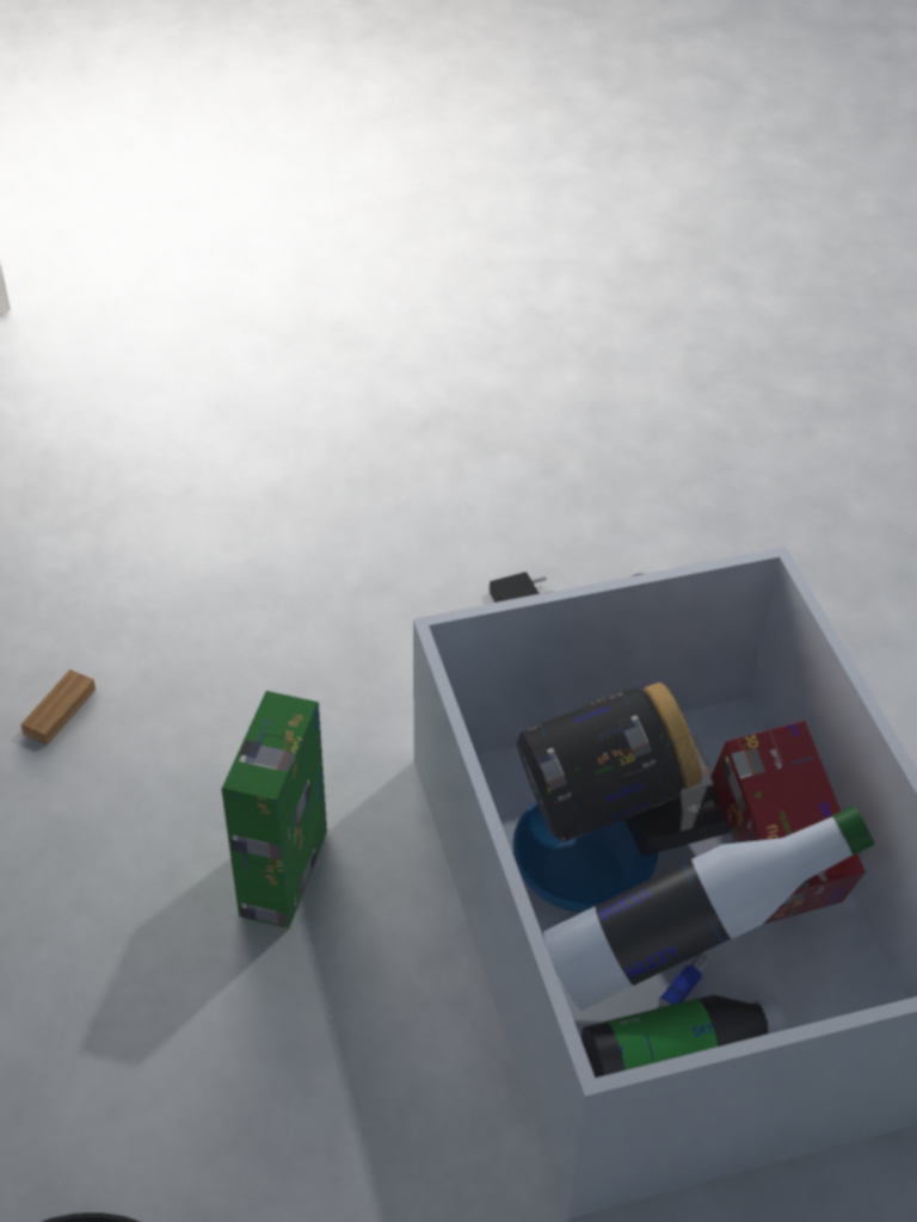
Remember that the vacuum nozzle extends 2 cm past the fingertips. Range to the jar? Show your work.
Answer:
True size ≈ 11.9 cm
Endpoints: (533, 790), (687, 729)
Size in pixels = √((687 − 533)² + (790 − 729)²) = 166 px
Focal length ≈ 1720 px
Depth = focal length × true size / size in pixels = 1720 × 11.9 / 166 = 123.3 cm
